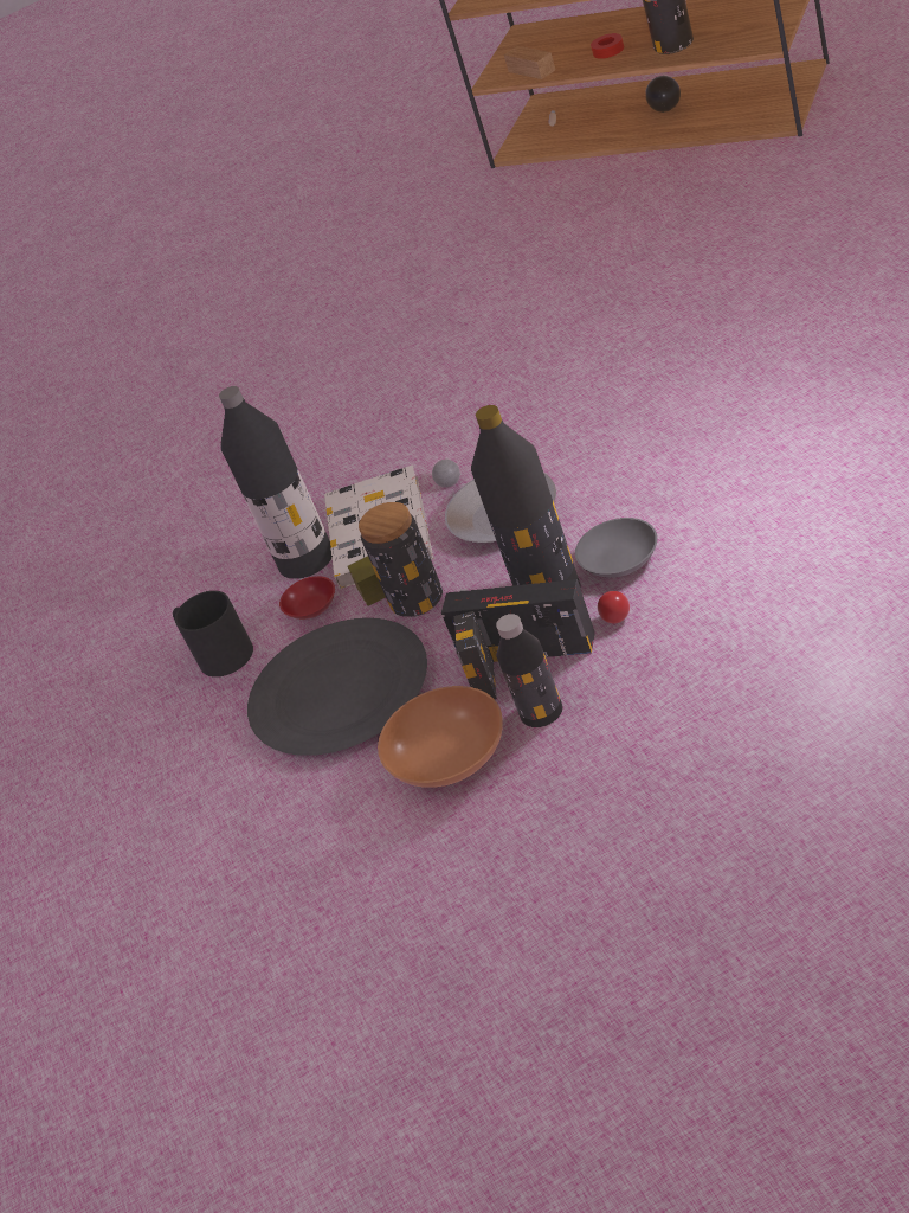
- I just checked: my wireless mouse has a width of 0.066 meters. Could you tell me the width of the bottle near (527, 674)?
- Something like 0.06 meters.
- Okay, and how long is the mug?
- 0.12 meters, roughly.
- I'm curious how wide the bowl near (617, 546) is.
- 0.11 meters wide.
